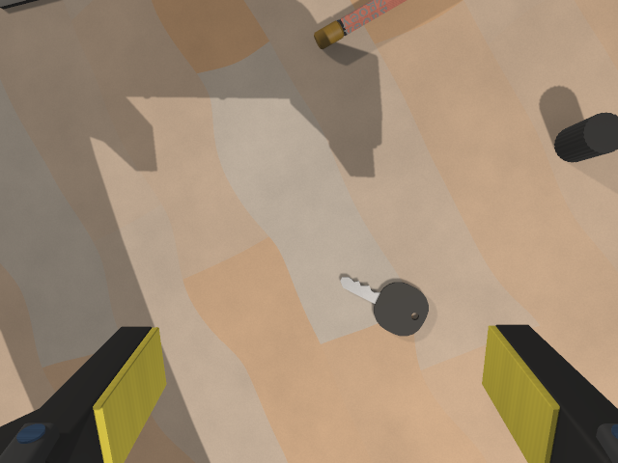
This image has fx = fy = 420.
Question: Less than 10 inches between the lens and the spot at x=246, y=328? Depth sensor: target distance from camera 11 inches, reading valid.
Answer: Nope

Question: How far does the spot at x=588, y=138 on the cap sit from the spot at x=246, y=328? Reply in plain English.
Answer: A straight line from the spot at x=588, y=138 on the cap to the spot at x=246, y=328 would be 8.9 inches long.

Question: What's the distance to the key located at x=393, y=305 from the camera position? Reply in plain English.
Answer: The z-distance from the camera to the key located at x=393, y=305 is 10.5 inches.

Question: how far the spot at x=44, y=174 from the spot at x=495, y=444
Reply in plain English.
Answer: In the real scene, the spot at x=44, y=174 and the spot at x=495, y=444 are separated by 13.6 inches, point to point.

